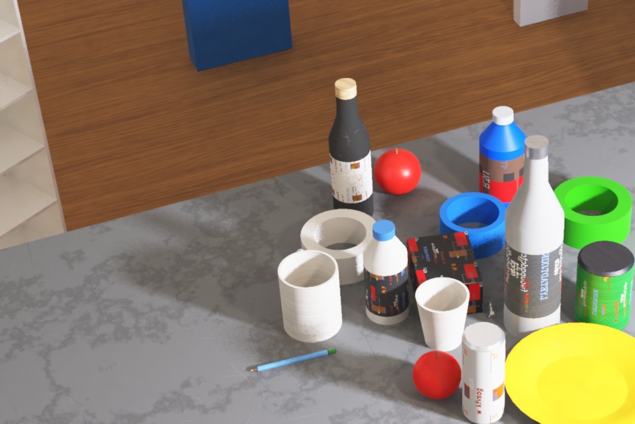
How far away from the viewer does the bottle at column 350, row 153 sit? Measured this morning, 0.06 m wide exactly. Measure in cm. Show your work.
Physical size ≈ 6.0 cm (given)
Opposite edges: (329, 149), (369, 147)
Size in the image = √((369 - 329)² + (149 - 147)²) = 40 px
Focal length ≈ 1490 px
Distance = focal length · physical size / size in the image = 1490 · 6.0 / 40 = 223.5 cm
